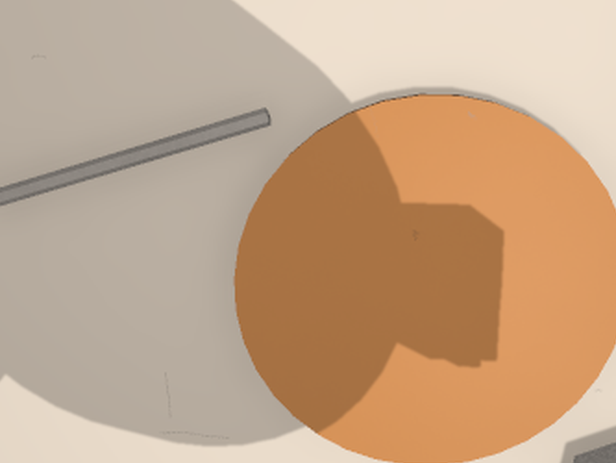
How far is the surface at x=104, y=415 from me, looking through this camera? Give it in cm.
The depth of the surface at x=104, y=415 is 17.4 cm.
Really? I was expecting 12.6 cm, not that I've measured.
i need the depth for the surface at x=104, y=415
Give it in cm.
Relative to the camera, the surface at x=104, y=415 sits at a depth of 17.4 cm.
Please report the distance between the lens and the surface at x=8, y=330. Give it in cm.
The distance from the camera to the surface at x=8, y=330 is 17 cm.
